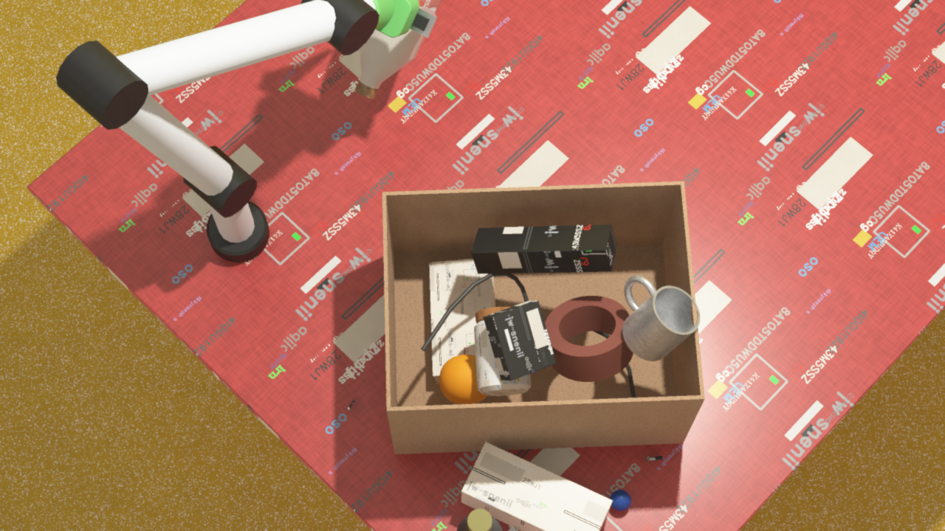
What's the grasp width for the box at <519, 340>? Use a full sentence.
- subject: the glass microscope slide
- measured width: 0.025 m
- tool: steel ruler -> Edge to edge, the box at <519, 340> spans 0.08 m.
